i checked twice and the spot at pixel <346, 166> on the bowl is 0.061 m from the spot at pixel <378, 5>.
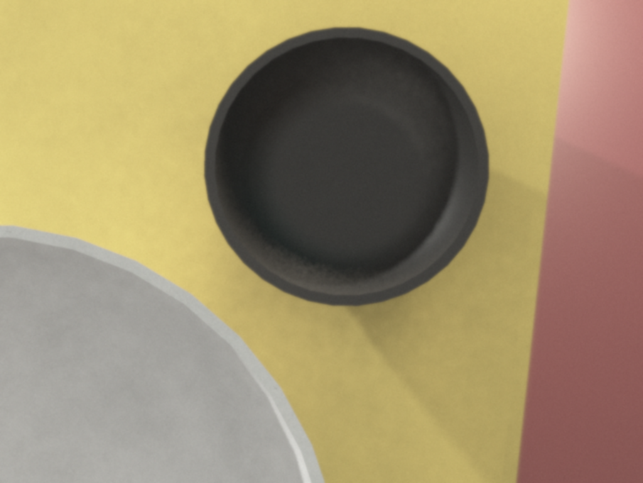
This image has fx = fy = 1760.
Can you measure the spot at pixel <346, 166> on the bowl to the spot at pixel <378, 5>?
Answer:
0.061 m.
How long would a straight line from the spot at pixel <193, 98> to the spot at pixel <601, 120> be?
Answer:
0.612 m.
